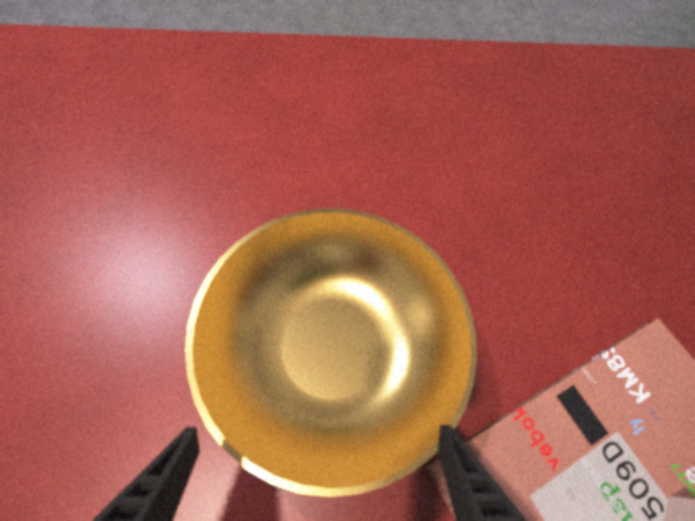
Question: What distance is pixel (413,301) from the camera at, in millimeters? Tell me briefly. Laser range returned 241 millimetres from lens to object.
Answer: The camera is 241 millimetres from pixel (413,301).

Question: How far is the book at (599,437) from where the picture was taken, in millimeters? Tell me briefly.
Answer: The camera is 221 millimetres from the book at (599,437).

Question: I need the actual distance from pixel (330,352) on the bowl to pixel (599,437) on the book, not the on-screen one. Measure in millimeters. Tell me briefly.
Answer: It comes to 158 millimetres.

